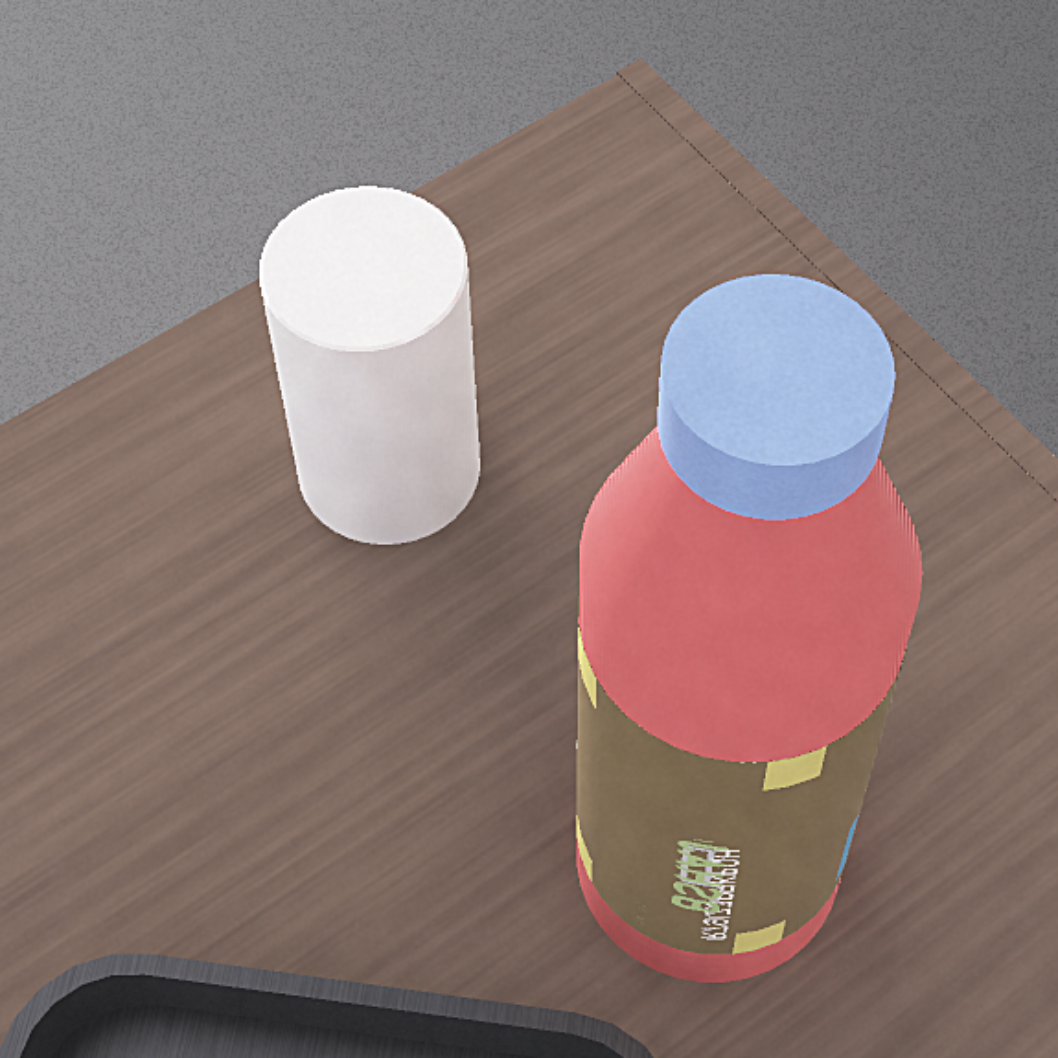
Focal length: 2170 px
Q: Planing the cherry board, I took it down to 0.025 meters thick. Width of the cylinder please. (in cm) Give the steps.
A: Distance ≈ 40.9 cm
Endpoints: (278, 372), (471, 360)
Size in pixels = √((471 − 278)² + (372 − 360)²) = 193 px
Real size = distance × size in pixels / focal length = 40.9 × 193 / 2170 = 3.6 cm
